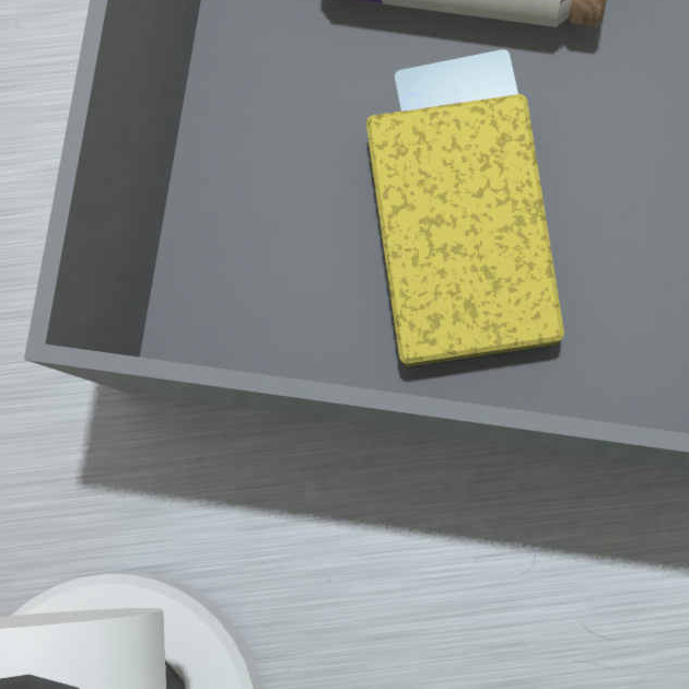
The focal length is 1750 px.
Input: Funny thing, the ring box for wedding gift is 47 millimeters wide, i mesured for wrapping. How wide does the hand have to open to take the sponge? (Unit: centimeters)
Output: About 7.1 cm.
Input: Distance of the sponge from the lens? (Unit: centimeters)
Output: That's 76.1 cm.
